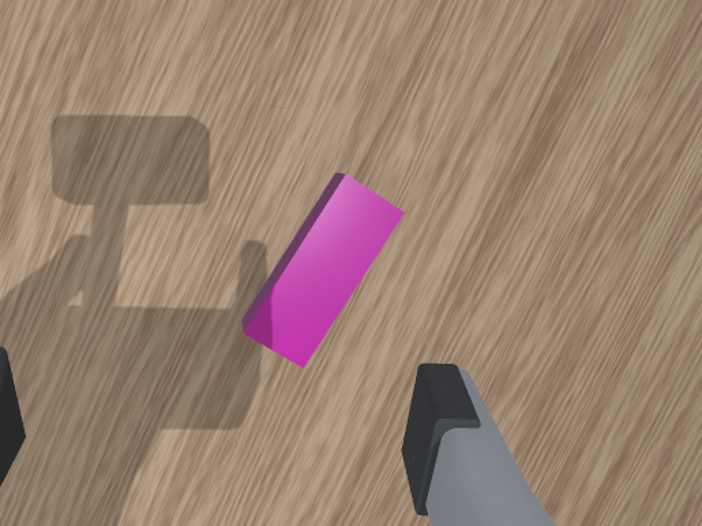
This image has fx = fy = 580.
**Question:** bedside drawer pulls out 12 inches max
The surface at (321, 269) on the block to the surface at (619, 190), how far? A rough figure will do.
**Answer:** about 8 inches

